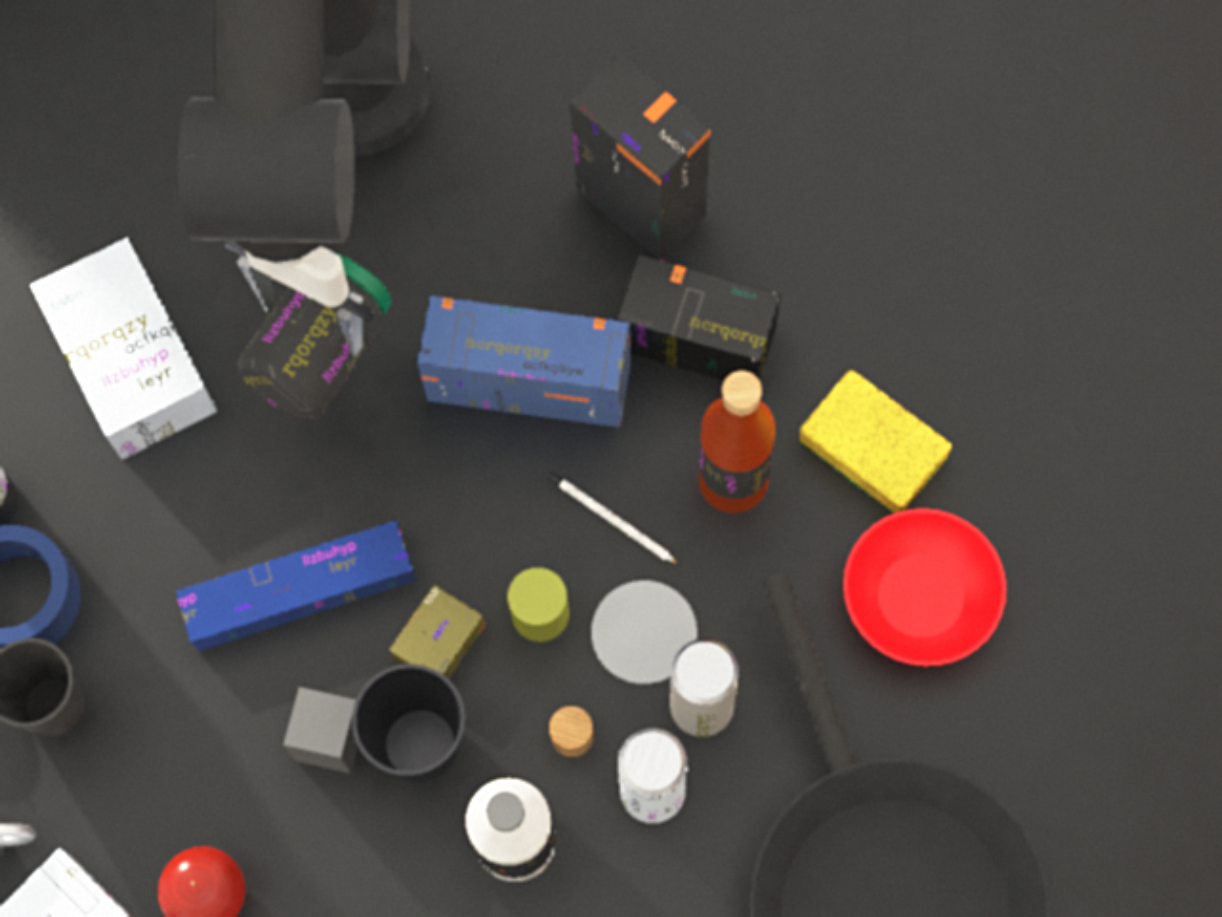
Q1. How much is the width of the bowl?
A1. ~13 centimetres

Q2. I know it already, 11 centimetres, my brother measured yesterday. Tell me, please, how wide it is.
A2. 11 centimetres

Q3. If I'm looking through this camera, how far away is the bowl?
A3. ~170 centimetres

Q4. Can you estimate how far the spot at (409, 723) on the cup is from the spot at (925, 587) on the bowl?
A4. ~37 centimetres

